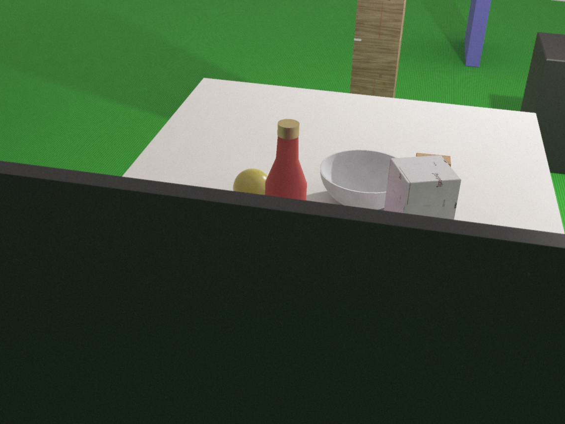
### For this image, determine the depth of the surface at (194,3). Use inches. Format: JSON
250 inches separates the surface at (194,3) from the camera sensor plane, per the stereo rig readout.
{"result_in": 250}

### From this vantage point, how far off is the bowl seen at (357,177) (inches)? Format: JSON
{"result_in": 68.6}

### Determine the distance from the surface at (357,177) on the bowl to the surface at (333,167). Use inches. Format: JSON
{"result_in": 2.6}

